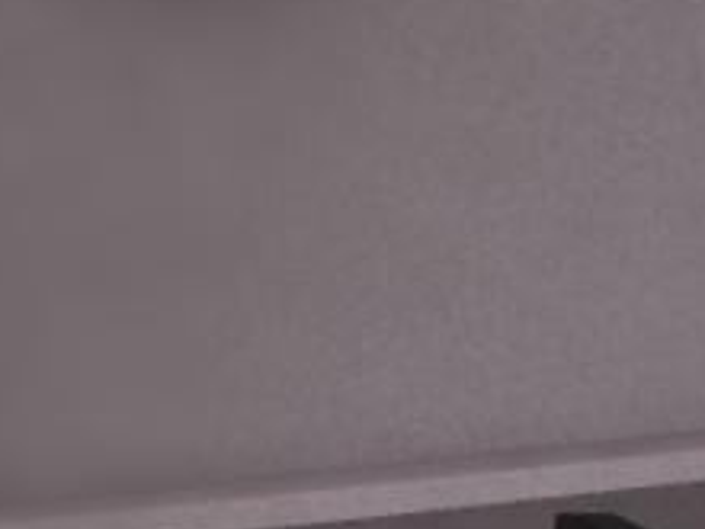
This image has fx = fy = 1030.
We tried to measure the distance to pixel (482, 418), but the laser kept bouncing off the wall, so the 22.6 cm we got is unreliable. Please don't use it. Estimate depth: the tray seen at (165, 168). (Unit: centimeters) That's 23 cm.
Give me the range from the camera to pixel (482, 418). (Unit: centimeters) Maybe 26.2 cm.
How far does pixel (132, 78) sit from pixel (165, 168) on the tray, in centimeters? Somewhere around 2.1 cm.
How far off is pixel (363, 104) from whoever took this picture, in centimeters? 24.2 cm from the camera.
